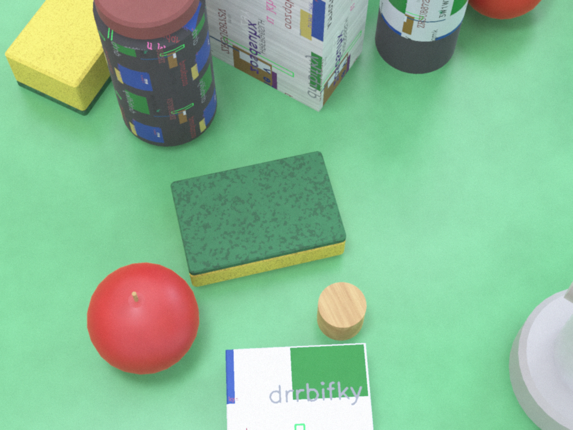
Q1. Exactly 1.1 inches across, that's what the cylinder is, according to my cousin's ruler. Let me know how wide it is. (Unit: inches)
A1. 1.1 inches

